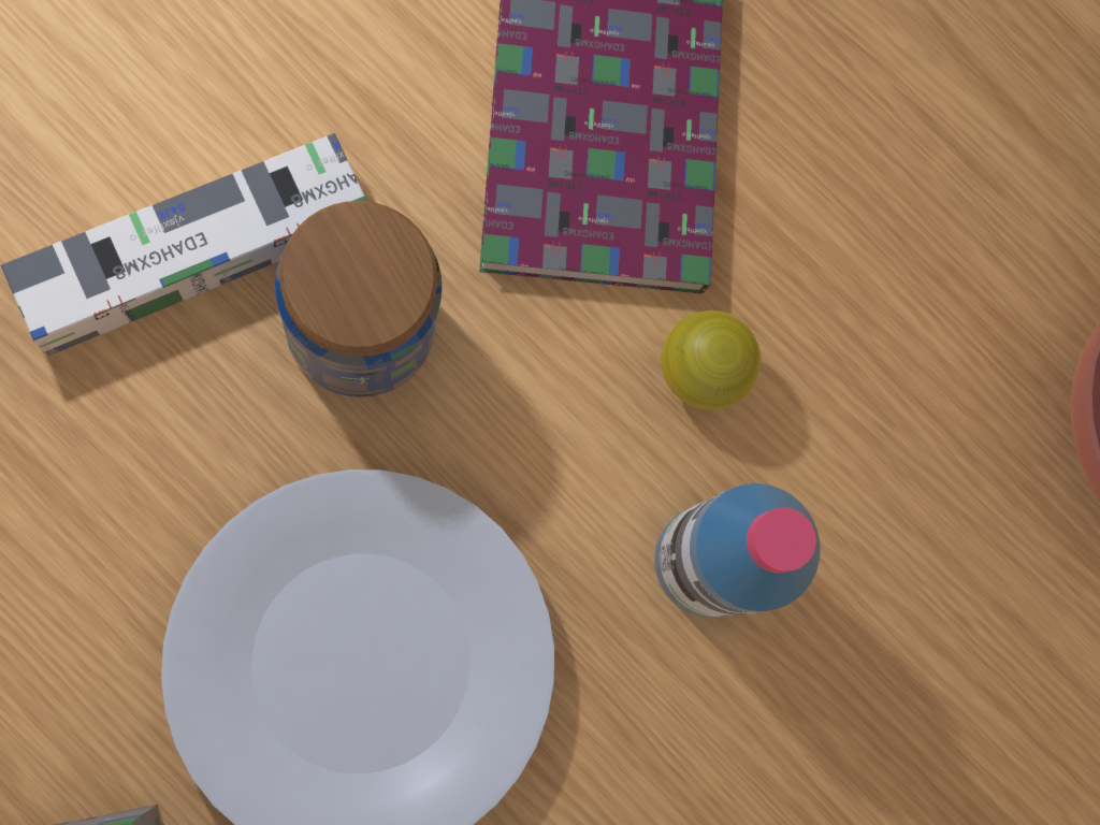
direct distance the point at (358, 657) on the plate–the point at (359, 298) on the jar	204 mm
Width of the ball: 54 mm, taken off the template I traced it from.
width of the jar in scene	81 mm
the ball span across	54 mm
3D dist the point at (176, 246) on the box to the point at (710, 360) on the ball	293 mm
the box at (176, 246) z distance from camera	719 mm
